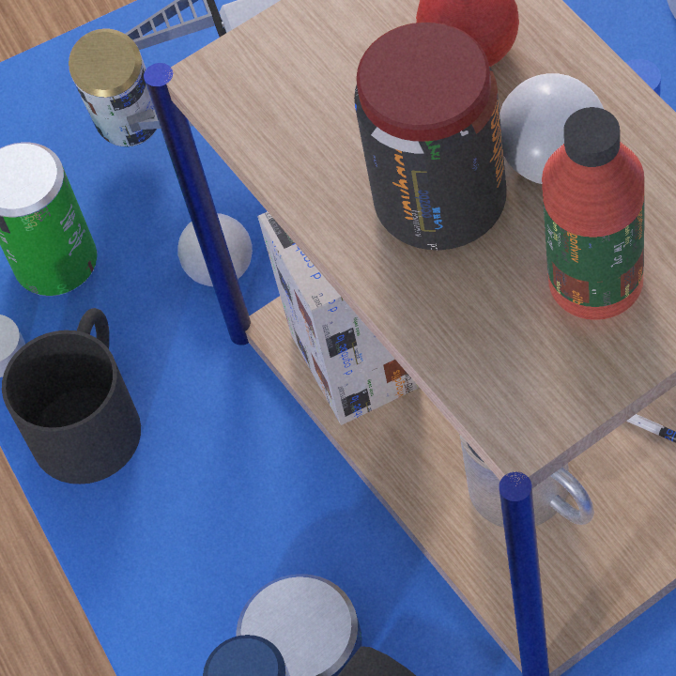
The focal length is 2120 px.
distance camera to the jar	117 cm
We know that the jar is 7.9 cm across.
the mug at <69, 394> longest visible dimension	11.5 cm
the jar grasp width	7.9 cm
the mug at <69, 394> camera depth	161.6 cm
